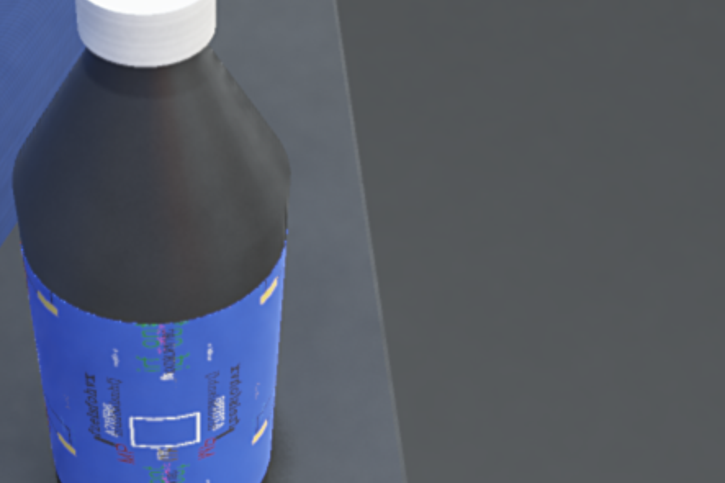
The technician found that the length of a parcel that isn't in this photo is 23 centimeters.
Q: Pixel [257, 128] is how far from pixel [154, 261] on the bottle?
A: approx. 4.1 centimeters
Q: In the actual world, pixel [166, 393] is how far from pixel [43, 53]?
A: approx. 19 centimeters
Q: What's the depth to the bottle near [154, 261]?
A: approx. 27.7 centimeters
